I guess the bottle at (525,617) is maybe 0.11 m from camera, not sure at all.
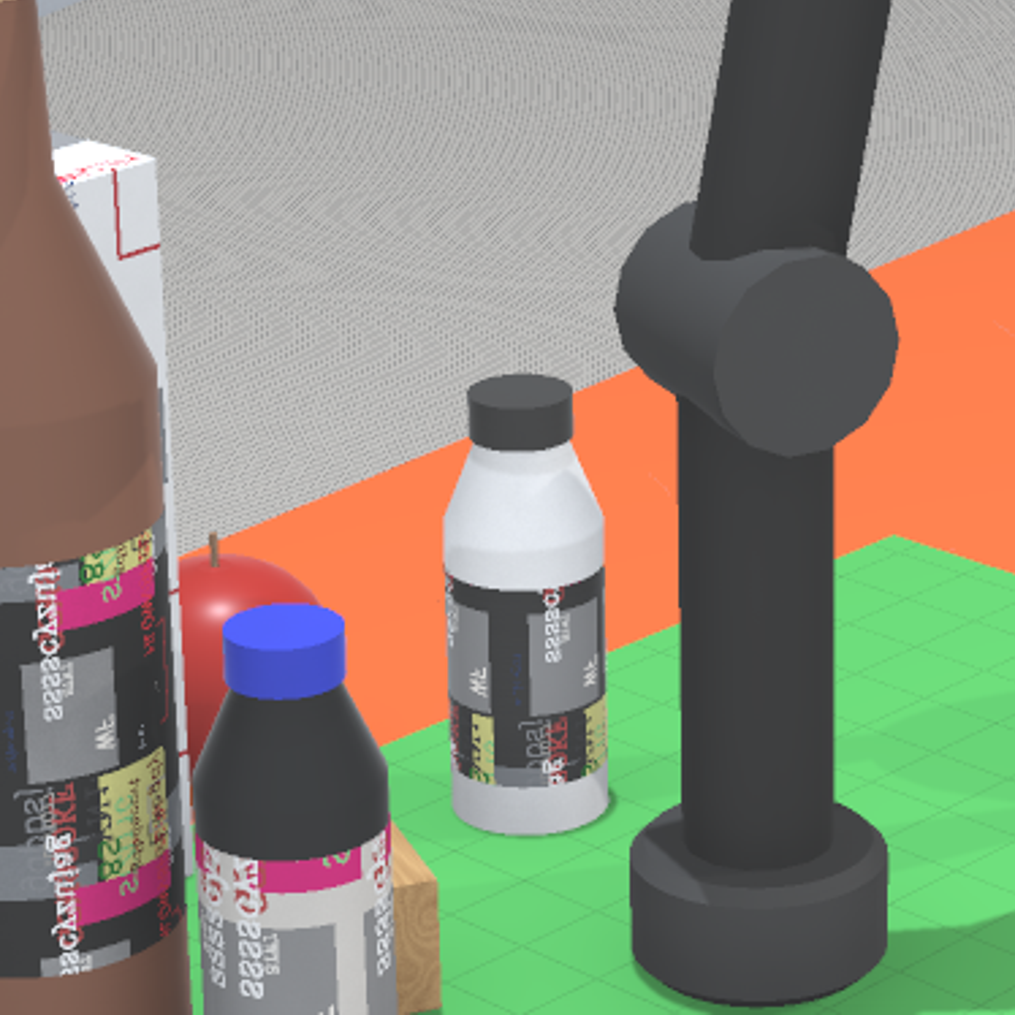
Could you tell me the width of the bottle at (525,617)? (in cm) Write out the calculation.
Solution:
Distance ≈ 123.5 cm
Edges: (445, 607), (603, 602)
Size in pixels = √((603 − 445)² + (607 − 602)²) = 158 px
Focal length ≈ 4320 px
Real size = distance × size in pixels ÷ focal length = 123.5 × 158 ÷ 4320 = 4.5 cm
